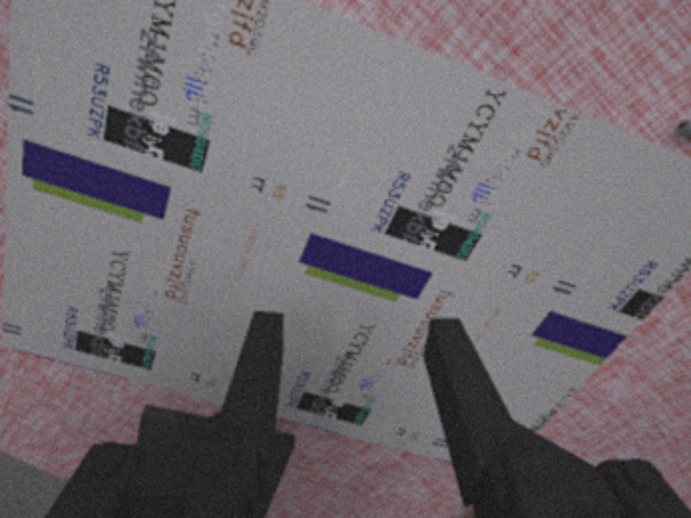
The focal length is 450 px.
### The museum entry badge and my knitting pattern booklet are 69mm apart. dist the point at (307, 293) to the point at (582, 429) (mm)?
184

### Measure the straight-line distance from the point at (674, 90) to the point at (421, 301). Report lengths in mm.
130

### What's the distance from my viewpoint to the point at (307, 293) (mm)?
219

